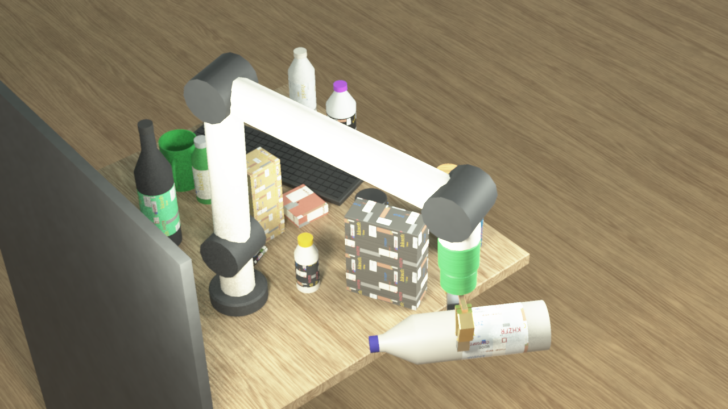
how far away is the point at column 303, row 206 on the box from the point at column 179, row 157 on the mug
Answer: 0.29 meters
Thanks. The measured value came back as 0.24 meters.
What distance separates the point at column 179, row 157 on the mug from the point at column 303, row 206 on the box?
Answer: 0.24 meters
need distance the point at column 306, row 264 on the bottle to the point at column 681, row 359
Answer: 1.09 meters
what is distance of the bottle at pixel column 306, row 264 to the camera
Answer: 1.87 meters
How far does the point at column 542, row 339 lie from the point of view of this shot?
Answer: 1.65 meters
